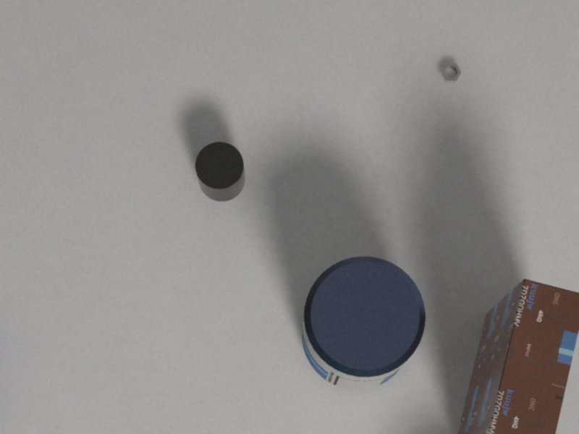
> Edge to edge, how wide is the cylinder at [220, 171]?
Around 3.2 cm across.
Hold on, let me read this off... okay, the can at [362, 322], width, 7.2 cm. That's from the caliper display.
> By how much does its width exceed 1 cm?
It works out to 6.2 cm.
